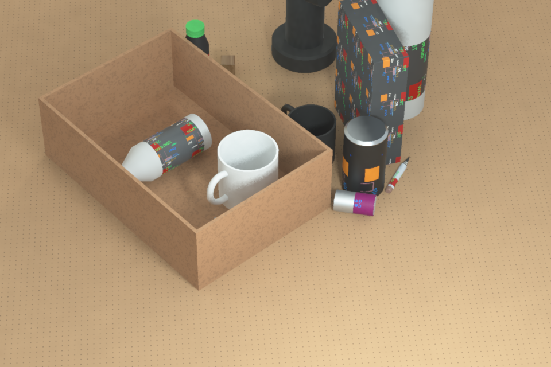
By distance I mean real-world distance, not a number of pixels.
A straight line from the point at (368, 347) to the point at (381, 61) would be 0.4 m long.
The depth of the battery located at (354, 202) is 2.4 m.
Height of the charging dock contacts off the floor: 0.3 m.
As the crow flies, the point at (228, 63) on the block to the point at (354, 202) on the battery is 0.4 m.
